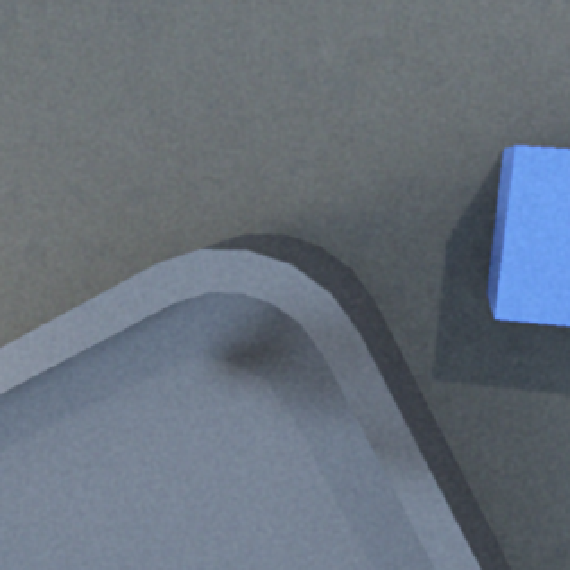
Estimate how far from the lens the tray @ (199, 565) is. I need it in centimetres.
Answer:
Roughly 18.9 centimeters.
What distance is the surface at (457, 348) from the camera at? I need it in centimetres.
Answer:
Approximately 17.4 centimeters.
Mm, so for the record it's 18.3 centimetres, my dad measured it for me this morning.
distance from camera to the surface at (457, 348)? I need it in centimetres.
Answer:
18.3 centimeters.
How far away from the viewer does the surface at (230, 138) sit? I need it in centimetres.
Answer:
The camera is 18.6 centimeters from the surface at (230, 138).
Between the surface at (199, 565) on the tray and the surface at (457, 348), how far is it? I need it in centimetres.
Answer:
Straight line: 8.4 centimeters.
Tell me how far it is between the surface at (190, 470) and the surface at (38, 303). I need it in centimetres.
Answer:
Straight line: 5.5 centimeters.
